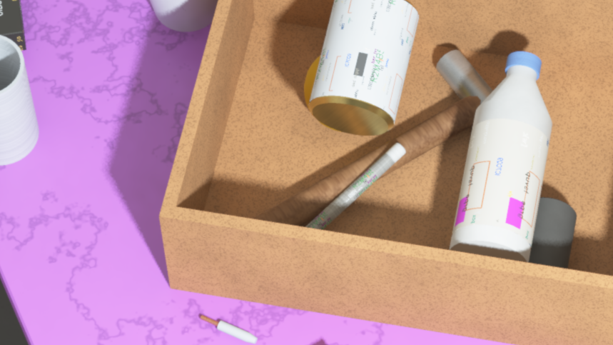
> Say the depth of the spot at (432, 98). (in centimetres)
242
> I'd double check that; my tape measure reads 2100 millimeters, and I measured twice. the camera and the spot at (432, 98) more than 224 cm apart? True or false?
false
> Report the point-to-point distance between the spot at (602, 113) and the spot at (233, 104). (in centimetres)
29
